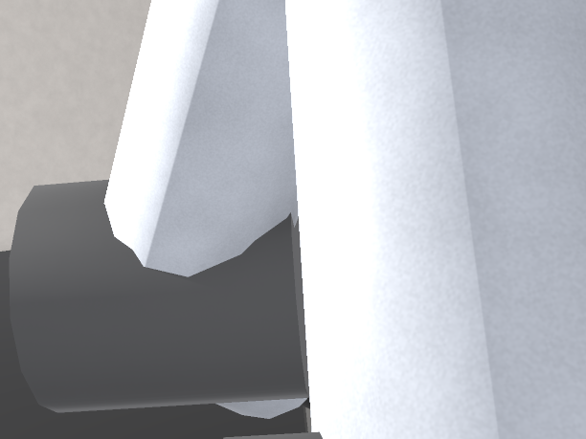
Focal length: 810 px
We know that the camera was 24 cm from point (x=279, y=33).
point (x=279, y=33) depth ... 24 cm
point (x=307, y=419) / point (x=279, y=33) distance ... 22.6 cm
